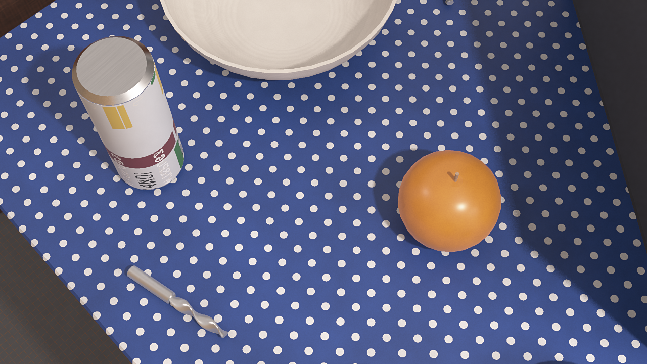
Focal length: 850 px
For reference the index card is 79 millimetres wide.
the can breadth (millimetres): 52
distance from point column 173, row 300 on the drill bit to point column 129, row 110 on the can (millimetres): 145
